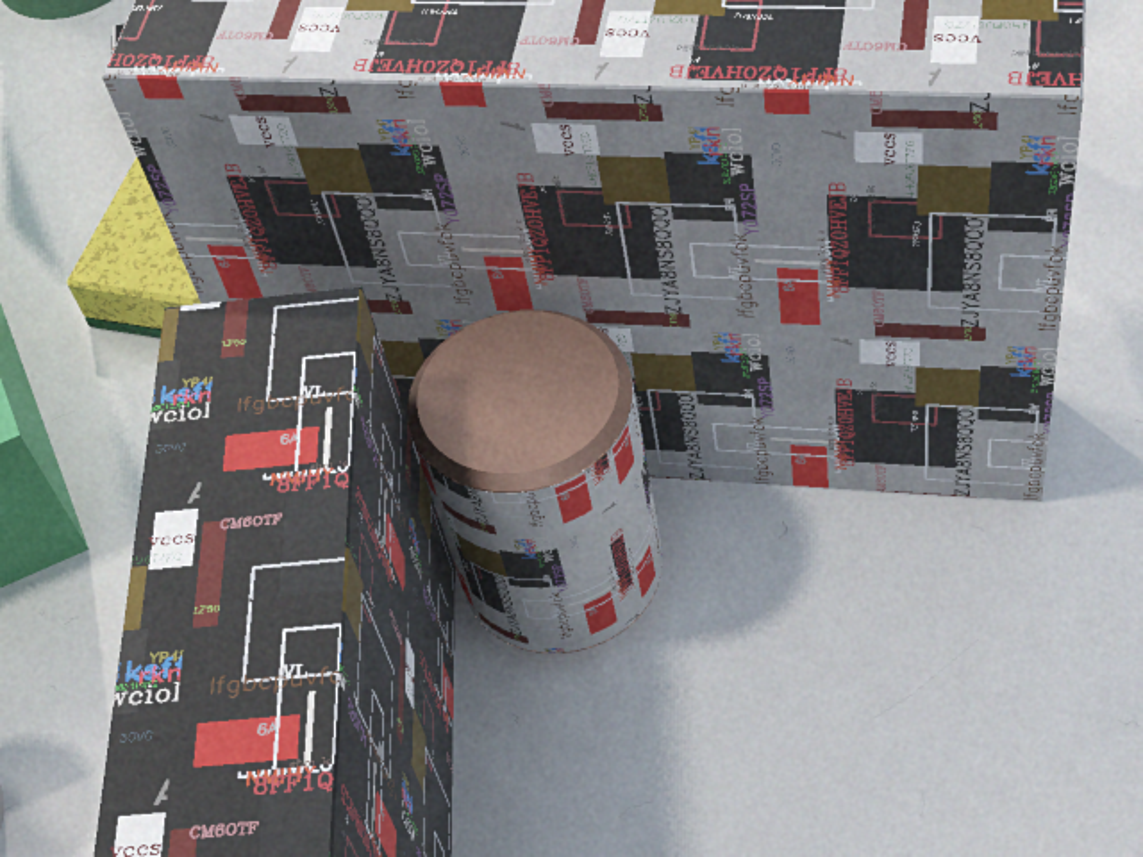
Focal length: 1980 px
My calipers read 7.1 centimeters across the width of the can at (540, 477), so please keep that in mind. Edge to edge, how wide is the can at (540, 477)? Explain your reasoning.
True size ≈ 7.1 cm (from the question)
So the width is 7.1 cm.
